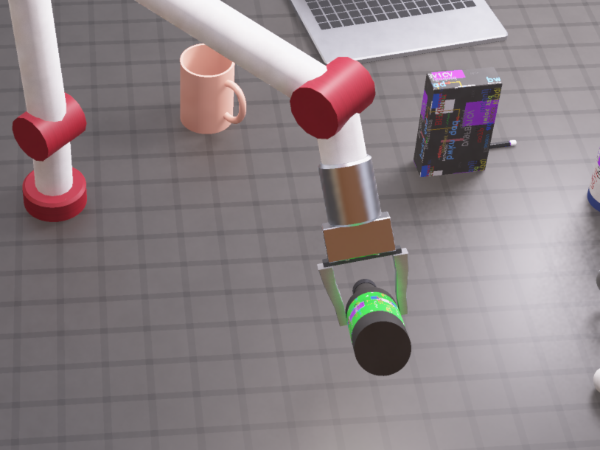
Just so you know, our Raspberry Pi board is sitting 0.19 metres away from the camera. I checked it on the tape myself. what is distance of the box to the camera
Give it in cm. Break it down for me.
Physical size ≈ 10.3 cm
Endpoints: (420, 116), (493, 127)
Apparent size = √((493 - 420)² + (127 - 116)²) = 74 px
Focal length ≈ 1390 px
Depth = focal length · physical size / apparent size = 1390 · 10.3 / 74 = 193.5 cm
